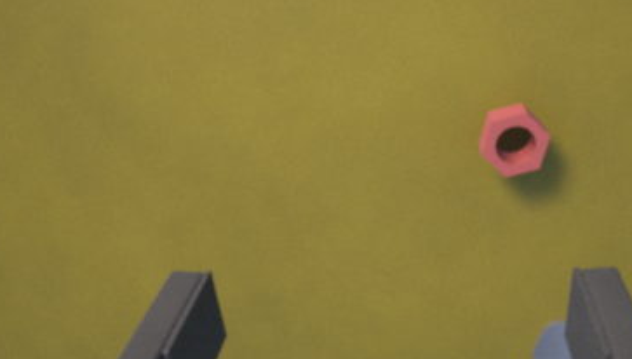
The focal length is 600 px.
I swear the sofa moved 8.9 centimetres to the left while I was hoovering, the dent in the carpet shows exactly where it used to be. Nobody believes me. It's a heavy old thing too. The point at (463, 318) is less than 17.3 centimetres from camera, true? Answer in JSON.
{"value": false}
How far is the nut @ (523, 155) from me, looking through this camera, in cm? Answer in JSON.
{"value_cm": 18.2}
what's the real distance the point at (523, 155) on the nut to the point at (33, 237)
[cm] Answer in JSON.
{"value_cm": 20}
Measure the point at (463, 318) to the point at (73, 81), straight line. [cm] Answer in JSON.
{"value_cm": 16.9}
